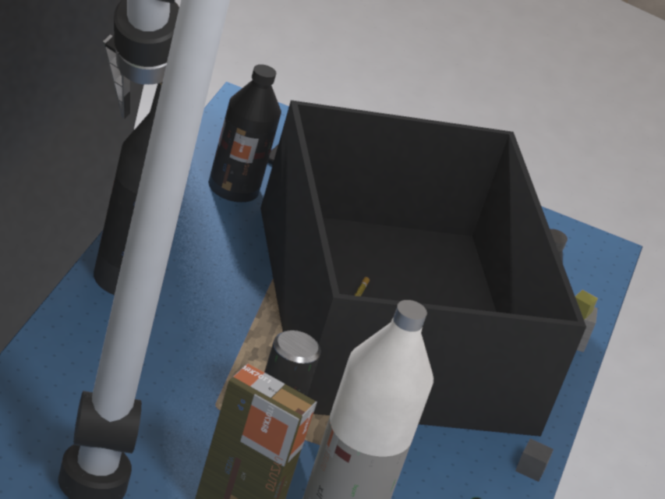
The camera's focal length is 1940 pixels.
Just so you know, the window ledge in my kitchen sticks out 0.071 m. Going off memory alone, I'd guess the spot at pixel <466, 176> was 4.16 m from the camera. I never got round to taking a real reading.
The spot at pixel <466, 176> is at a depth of 2.55 m.
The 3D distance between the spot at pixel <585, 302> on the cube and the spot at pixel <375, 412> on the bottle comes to 0.57 m.
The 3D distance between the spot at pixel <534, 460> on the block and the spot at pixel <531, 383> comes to 0.09 m.
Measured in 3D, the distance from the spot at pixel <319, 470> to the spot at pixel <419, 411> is 0.13 m.
